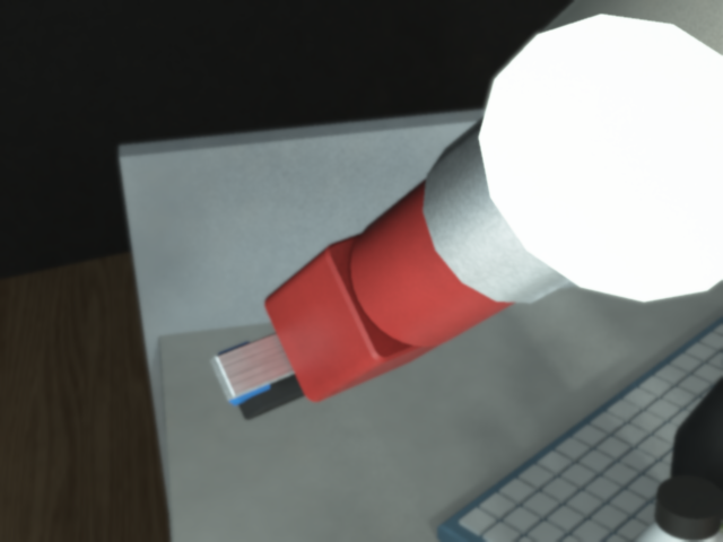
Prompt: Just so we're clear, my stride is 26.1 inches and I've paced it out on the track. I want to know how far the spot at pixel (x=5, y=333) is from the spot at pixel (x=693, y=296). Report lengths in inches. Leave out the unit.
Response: 74.8

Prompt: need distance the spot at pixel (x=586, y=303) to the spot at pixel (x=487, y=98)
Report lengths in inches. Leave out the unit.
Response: 83.2

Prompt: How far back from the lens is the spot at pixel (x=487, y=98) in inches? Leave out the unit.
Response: 122.1

